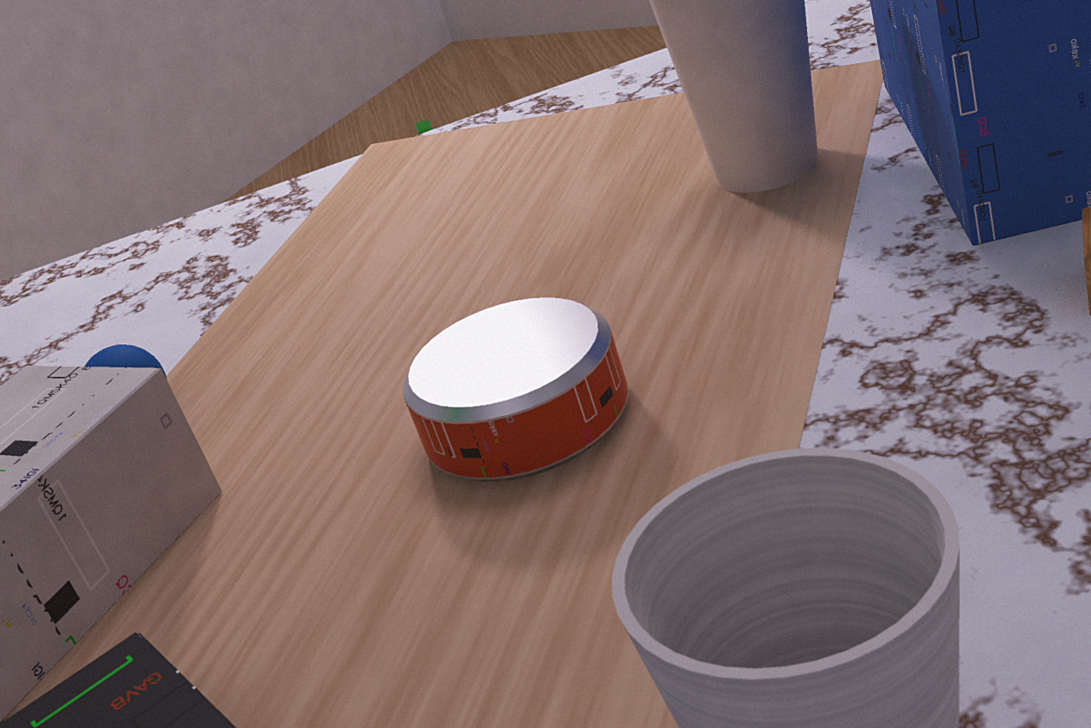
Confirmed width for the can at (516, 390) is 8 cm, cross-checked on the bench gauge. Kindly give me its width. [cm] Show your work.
Actual size: about 8.0 cm (your figure)
There's nothing to calculate: the width is 8.0 cm.
